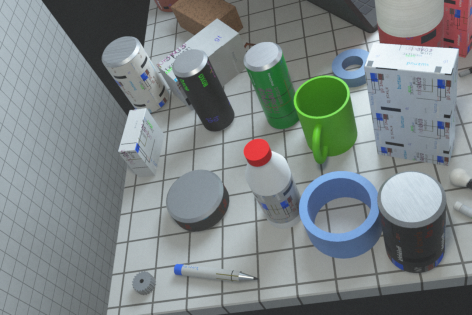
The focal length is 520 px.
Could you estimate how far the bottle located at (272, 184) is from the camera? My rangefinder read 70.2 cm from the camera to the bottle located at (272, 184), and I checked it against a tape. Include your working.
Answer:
Depth = 70.2 cm (from the question)
There's nothing to calculate: the depth is 70.2 cm.
